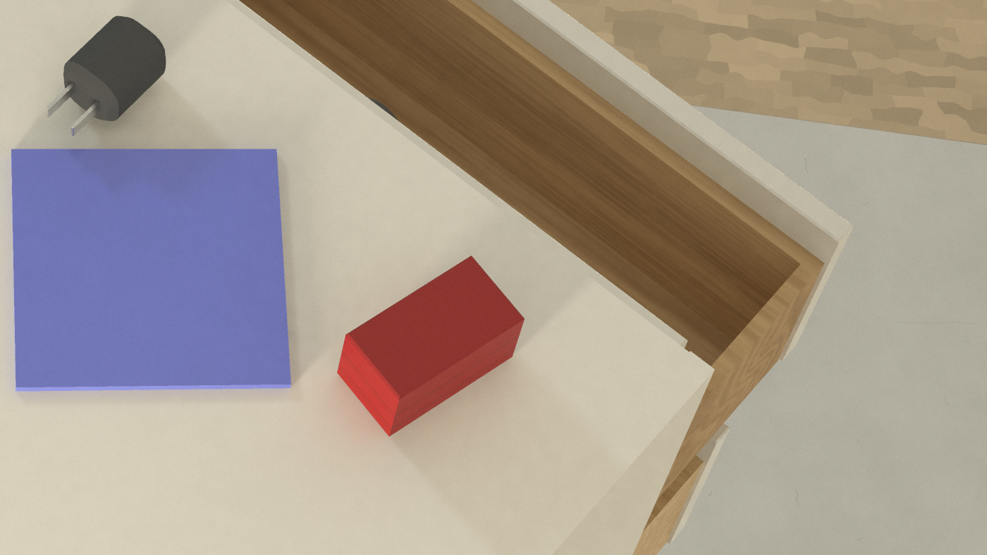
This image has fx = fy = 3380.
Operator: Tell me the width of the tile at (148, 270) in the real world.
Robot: approx. 0.1m
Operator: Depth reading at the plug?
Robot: approx. 1.32m
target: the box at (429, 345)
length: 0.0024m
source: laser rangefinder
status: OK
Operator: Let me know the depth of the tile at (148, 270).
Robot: approx. 1.31m
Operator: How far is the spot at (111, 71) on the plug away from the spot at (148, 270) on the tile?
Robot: approx. 0.08m
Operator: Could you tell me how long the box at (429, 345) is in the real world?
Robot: About 0.07m, going by the photo. Is 0.0024m a typo?
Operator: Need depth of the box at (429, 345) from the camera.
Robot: approx. 1.28m
